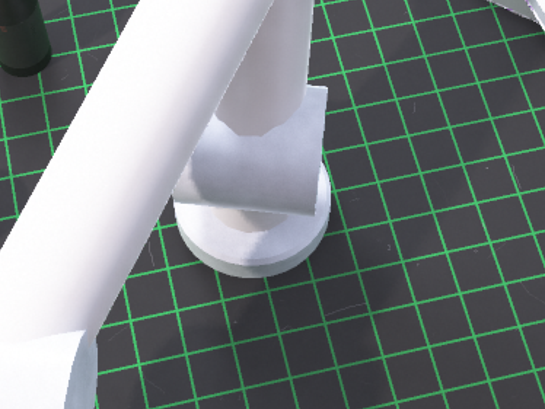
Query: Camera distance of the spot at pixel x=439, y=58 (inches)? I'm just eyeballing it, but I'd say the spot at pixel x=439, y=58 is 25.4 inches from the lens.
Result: 43.4 inches.
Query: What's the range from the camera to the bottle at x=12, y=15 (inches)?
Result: 39.6 inches.
